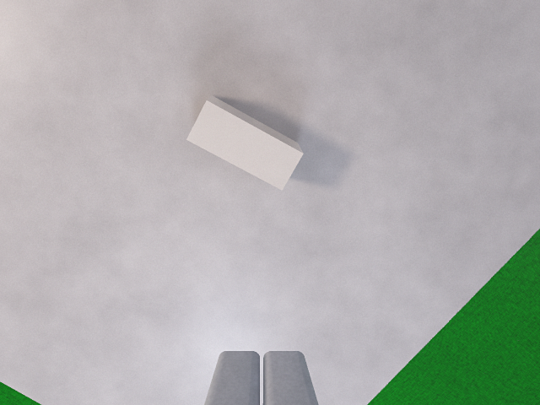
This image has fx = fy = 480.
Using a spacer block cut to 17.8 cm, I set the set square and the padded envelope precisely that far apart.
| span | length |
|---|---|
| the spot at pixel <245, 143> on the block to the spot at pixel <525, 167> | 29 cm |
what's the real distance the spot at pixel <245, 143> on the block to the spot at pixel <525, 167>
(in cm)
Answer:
In the real scene, the spot at pixel <245, 143> on the block and the spot at pixel <525, 167> are separated by 29 cm, point to point.
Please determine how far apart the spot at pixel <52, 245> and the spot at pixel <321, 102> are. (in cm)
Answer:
The distance from the spot at pixel <52, 245> to the spot at pixel <321, 102> is 30.9 cm.
